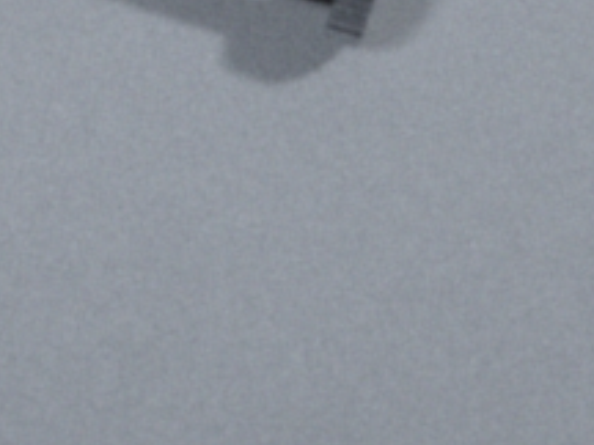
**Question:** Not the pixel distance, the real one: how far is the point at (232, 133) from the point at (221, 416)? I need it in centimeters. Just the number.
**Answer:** 4.3

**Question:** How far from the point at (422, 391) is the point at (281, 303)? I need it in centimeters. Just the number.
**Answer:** 2.4

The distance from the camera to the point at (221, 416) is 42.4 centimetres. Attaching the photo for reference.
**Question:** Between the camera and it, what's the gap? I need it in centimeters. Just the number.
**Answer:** 42.4

